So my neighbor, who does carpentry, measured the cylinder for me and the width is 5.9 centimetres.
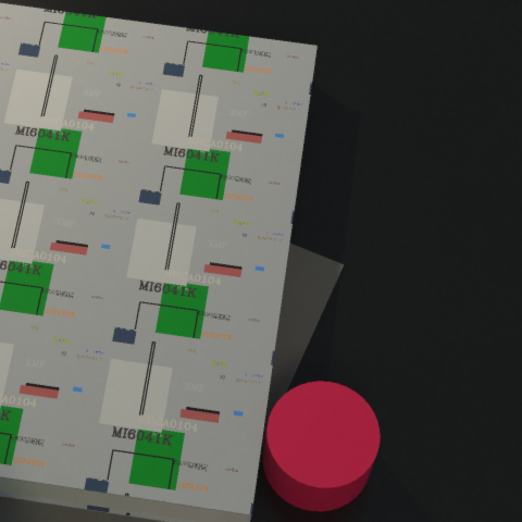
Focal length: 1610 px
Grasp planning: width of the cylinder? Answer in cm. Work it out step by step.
Physical size ≈ 5.9 cm (from the question)
Answer: 5.9 cm
